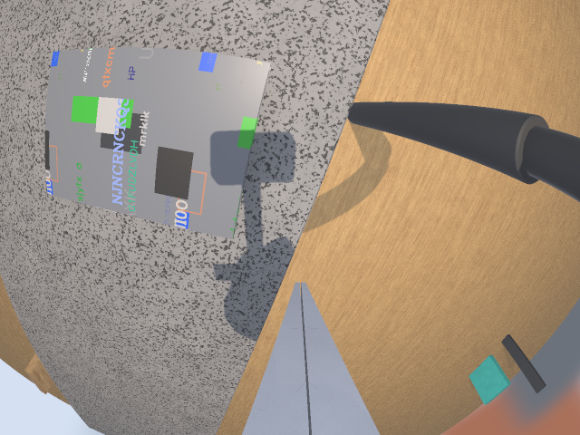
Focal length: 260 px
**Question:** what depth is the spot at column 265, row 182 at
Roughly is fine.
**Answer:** 24cm

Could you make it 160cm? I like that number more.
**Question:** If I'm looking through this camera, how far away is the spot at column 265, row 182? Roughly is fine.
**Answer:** 24cm

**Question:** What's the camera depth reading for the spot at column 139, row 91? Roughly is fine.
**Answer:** 18cm

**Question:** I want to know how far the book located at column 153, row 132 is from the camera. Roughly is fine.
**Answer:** 19cm

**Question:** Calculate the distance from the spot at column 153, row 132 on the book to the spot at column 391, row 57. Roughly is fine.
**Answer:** 102cm

